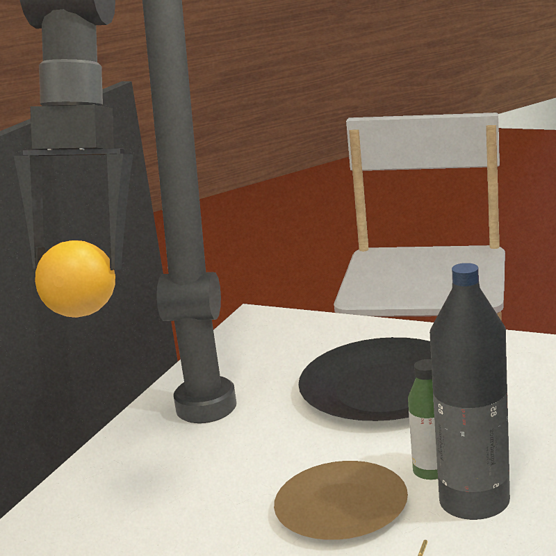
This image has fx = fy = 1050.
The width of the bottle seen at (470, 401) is 0.09 m.
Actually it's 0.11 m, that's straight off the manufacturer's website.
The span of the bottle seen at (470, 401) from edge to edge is 0.11 m.
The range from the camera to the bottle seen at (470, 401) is 1.55 m.
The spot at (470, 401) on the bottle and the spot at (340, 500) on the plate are 0.3 m apart.
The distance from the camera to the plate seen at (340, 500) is 1.69 m.
